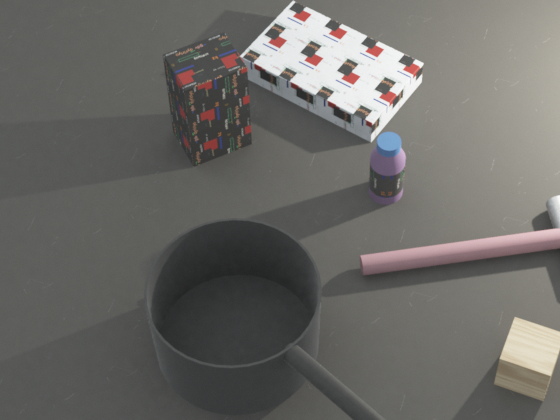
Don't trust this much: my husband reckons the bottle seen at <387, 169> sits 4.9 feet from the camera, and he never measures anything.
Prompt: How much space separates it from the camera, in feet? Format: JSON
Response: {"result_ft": 5.3}

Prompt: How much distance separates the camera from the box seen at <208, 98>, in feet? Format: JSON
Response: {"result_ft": 5.4}

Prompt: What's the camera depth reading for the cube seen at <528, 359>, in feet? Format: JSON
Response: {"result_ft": 4.9}

